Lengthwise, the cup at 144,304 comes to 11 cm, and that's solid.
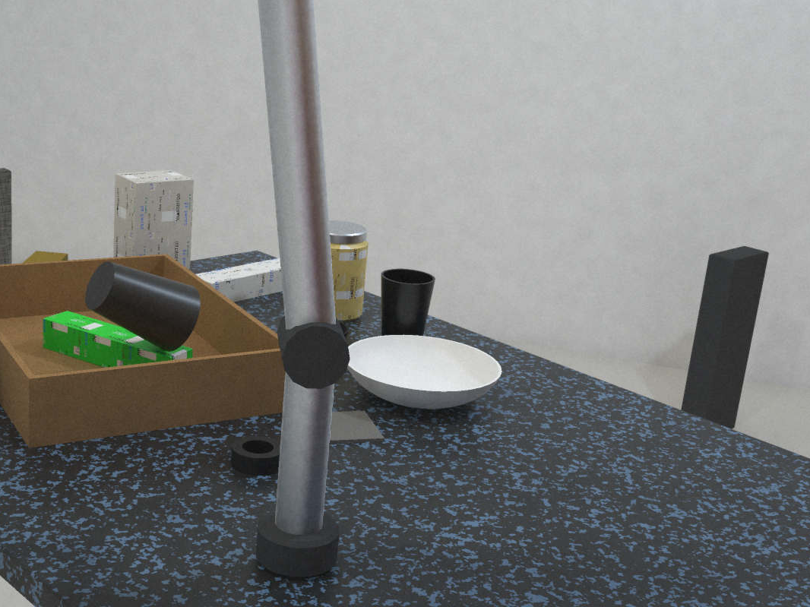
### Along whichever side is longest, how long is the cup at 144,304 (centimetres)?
11 cm

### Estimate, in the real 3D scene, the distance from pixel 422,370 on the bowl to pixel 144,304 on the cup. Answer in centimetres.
about 32 cm

